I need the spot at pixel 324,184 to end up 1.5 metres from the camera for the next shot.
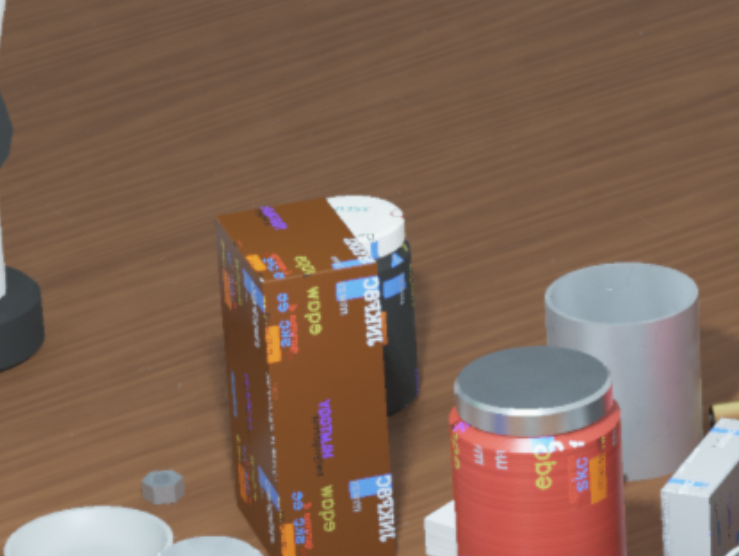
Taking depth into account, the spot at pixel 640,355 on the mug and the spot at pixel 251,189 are 0.48 metres apart.
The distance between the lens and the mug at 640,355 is 2.63 metres.
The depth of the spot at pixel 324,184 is 3.05 metres.
